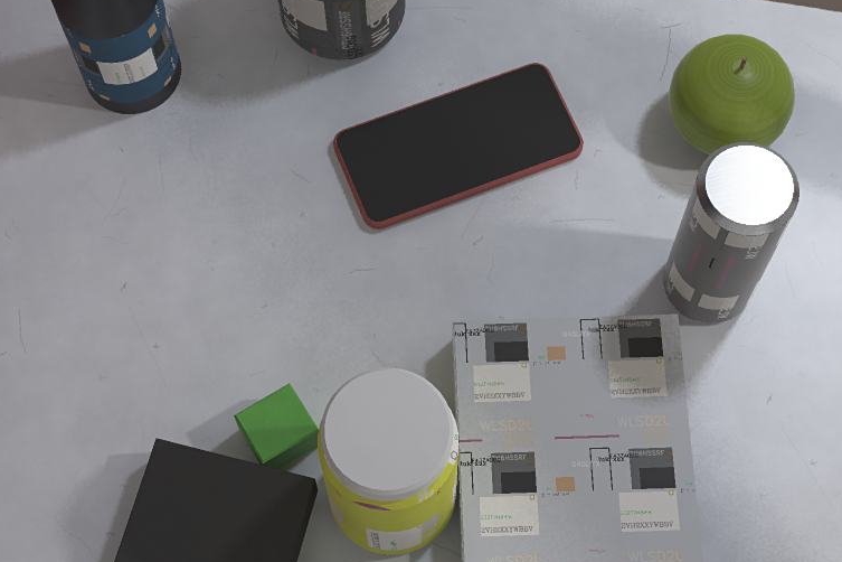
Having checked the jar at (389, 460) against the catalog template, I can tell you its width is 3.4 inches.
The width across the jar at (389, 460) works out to 3.4 inches.
